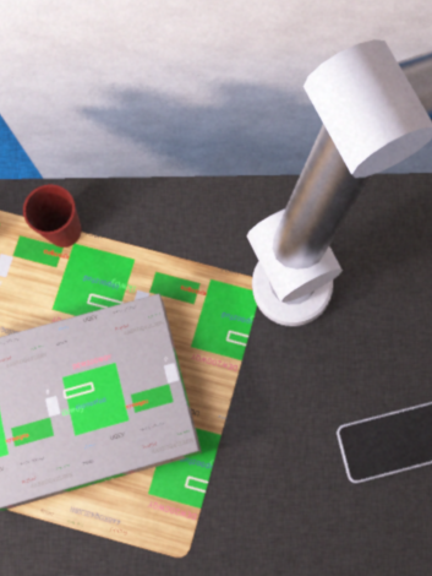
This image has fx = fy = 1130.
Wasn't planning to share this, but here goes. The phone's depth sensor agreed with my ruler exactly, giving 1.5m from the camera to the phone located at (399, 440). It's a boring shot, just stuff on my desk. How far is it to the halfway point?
0.75m.
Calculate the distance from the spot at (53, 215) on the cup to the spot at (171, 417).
0.33m.
